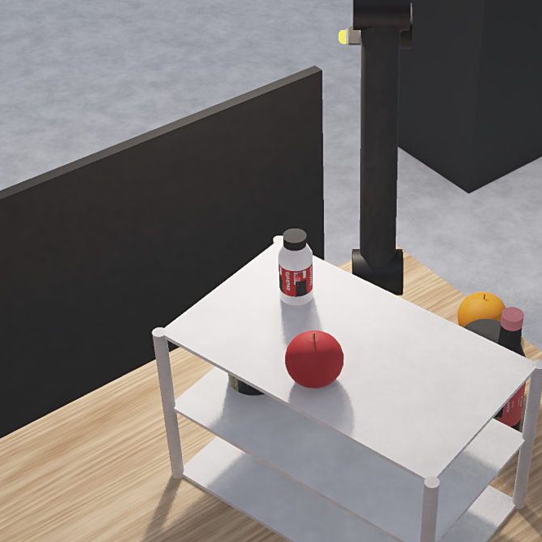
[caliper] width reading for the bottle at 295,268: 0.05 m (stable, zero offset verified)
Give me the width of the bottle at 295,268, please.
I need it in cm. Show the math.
True size ~ 5.0 cm (your figure)
There's nothing to calculate: the width is 5.0 cm.
